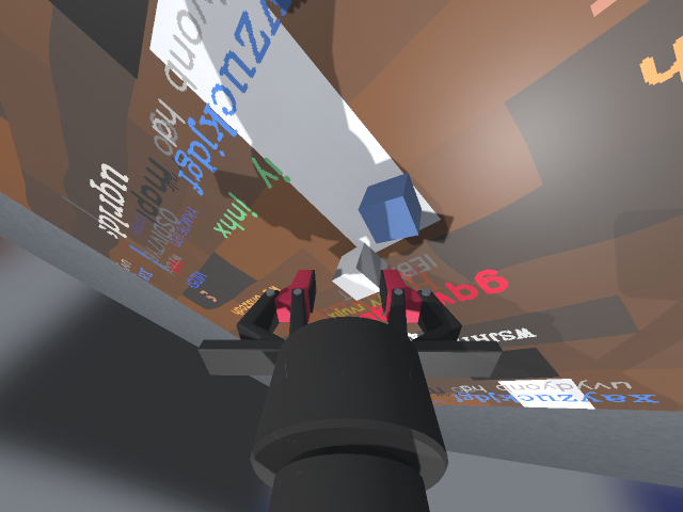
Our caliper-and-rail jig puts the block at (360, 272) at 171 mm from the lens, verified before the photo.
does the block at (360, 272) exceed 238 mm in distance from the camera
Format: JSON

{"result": false}

